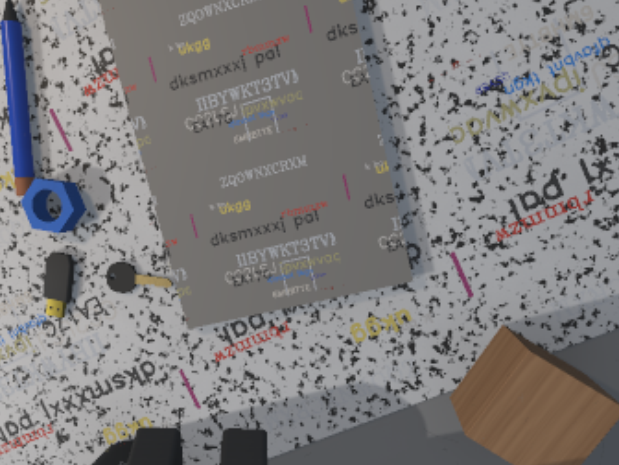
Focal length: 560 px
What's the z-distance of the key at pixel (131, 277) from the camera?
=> 355 mm.
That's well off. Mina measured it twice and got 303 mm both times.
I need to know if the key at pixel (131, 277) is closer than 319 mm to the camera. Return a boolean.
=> True
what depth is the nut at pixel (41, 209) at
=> 301 mm.
